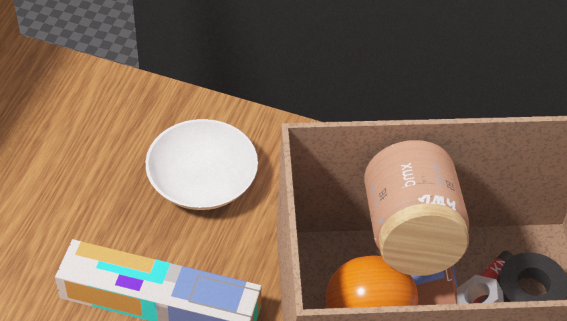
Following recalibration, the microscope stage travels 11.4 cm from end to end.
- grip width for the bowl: 11.4 cm
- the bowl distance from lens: 122.7 cm
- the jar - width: 8.2 cm
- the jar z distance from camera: 99.2 cm
